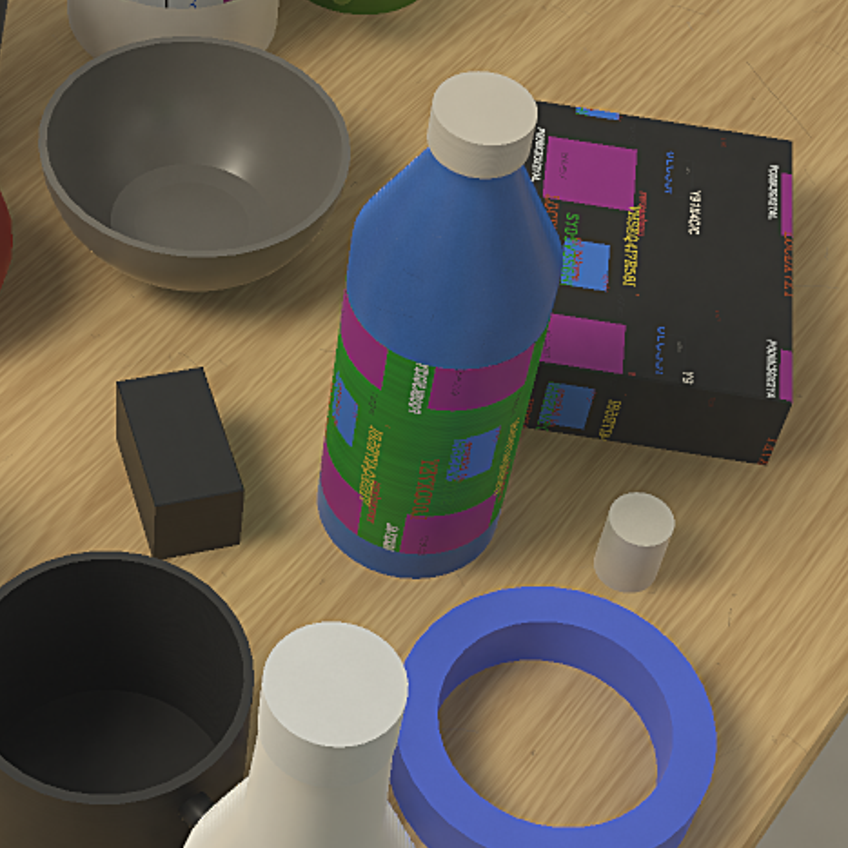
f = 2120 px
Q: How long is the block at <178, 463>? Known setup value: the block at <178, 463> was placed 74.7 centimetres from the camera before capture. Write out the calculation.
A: Depth ≈ 74.7 cm (from the question)
Edges: (154, 376), (206, 550)
Apparent span = √((206 − 154)² + (550 − 376)²) = 182 px
Actual span = depth × apparent span ÷ focal length = 74.7 × 182 ÷ 2120 = 6.4 cm
